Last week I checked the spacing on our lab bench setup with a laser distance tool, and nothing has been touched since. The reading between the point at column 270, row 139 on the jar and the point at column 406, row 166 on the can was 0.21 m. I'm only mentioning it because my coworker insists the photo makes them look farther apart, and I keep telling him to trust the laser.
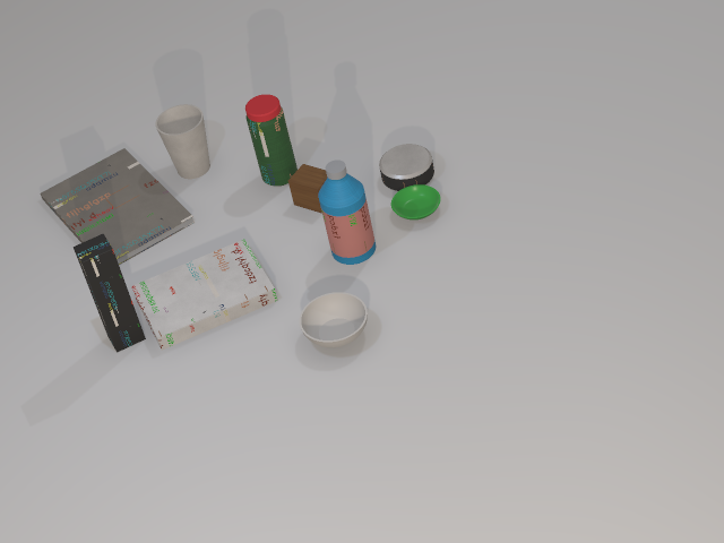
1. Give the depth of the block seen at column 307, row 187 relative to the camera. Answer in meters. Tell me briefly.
That's 2.41 m.
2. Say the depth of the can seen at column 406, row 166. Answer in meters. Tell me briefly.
The camera is 2.43 m from the can seen at column 406, row 166.
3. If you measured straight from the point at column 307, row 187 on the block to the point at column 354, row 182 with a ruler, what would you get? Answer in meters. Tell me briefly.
It comes to 0.15 m.
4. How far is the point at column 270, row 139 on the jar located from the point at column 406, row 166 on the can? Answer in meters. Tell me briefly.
0.21 m
